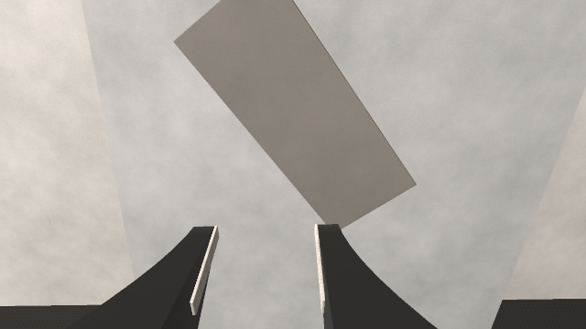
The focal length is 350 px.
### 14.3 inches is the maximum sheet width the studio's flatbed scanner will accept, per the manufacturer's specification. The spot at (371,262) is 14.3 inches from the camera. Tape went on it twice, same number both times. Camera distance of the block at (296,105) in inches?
7.8

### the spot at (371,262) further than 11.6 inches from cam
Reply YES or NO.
YES

